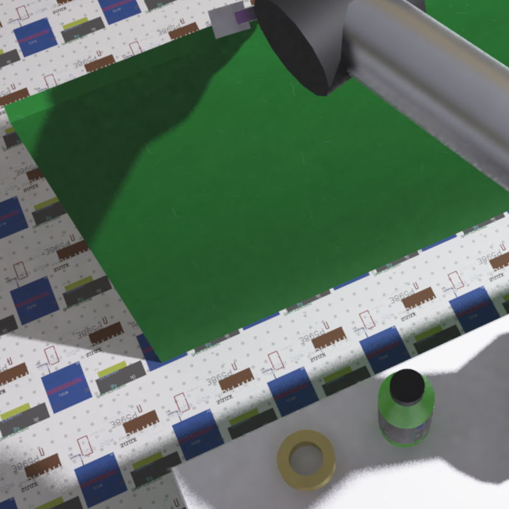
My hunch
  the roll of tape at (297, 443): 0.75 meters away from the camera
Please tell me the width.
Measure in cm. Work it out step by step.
Distance from the camera ≈ 104.2 cm
Edges: (280, 471), (333, 449)
Apparent size = sqrt((333 - 280)^2 + (471 - 449)^2) = 57 px
Focal length ≈ 1130 px
True size = distance from the camera * apparent size / focal length = 104.2 * 57 / 1130 = 5.3 cm
